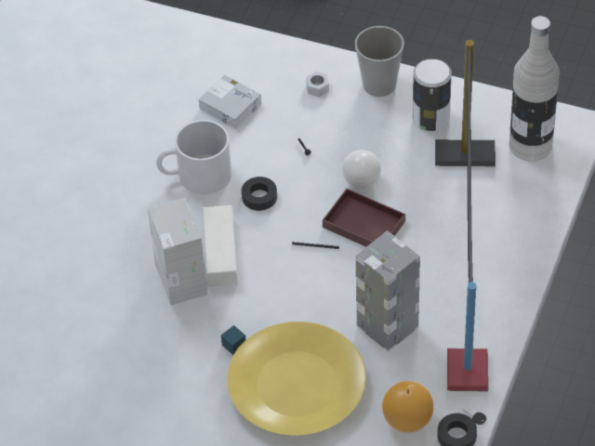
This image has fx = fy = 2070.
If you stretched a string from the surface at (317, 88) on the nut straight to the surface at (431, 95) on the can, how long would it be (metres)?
approximately 0.23 m

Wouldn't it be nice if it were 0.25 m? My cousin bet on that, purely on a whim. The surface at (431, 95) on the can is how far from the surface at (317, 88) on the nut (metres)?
approximately 0.23 m

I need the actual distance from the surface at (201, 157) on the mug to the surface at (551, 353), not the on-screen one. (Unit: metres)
approximately 1.09 m

